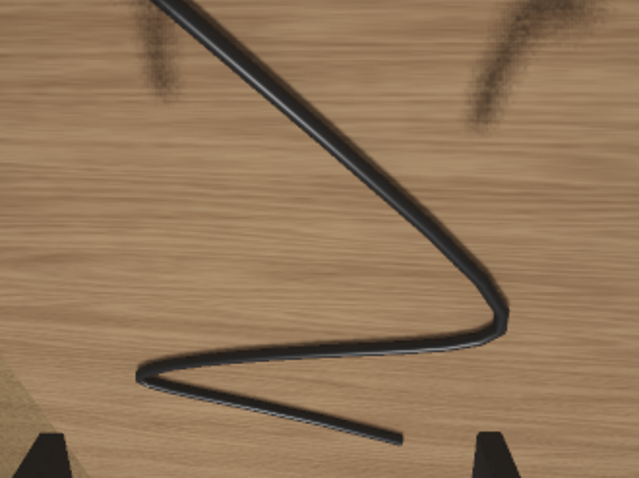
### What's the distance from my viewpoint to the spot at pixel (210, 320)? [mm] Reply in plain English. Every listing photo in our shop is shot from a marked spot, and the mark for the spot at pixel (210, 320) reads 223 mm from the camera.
It's 223 mm, as stated.

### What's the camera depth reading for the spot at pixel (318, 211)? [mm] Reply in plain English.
The depth is 178 mm.

